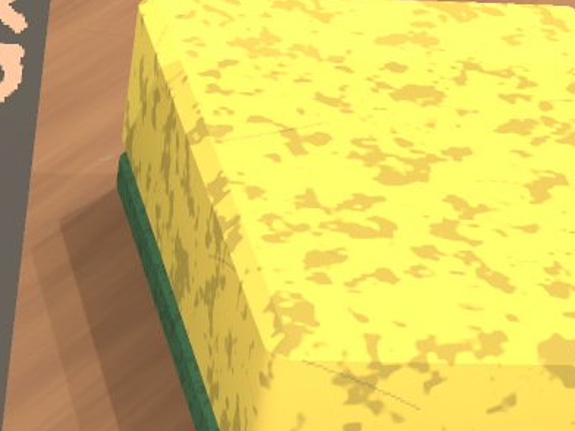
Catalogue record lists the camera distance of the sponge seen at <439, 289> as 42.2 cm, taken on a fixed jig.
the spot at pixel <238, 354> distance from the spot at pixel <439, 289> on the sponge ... 2.4 cm.
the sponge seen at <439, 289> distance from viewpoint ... 42.2 cm.
